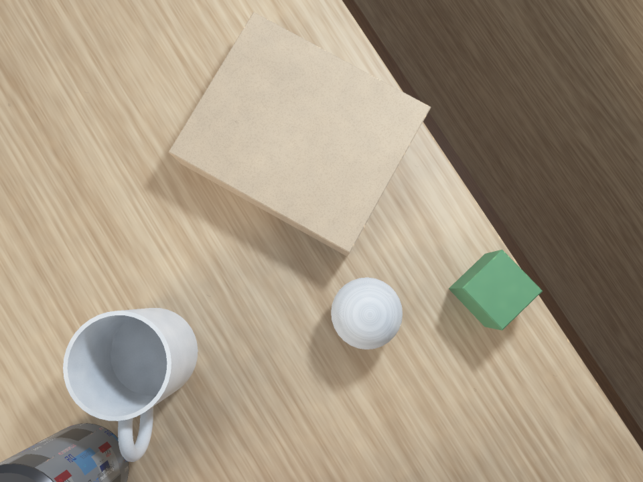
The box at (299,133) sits 41 cm from the camera.
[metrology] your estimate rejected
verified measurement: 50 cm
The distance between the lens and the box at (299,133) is 50 cm.
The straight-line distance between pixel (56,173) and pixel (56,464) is 29 cm.
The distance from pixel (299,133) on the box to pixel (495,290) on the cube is 24 cm.
